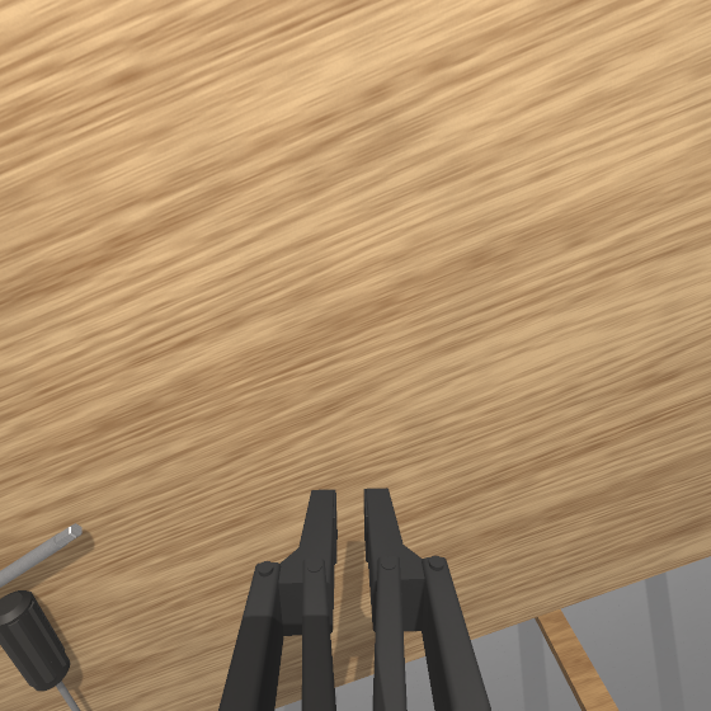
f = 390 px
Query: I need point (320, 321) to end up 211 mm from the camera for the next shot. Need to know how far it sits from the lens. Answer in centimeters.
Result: 16.9 centimeters from the camera.
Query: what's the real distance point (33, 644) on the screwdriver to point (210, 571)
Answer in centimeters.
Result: About 9.6 centimeters.
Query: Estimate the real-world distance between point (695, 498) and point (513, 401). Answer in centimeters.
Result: Close to 16.7 centimeters.
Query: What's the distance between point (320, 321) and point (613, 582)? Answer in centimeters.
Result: About 29.9 centimeters apart.
